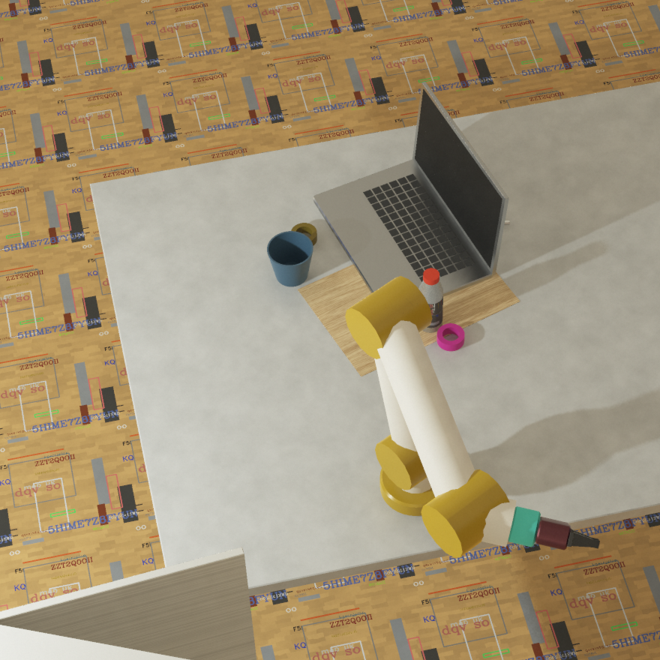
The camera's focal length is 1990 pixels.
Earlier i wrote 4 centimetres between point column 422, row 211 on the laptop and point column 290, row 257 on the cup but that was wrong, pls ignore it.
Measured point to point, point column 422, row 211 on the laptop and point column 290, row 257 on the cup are 28 centimetres apart.
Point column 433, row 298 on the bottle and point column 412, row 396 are 56 centimetres apart.
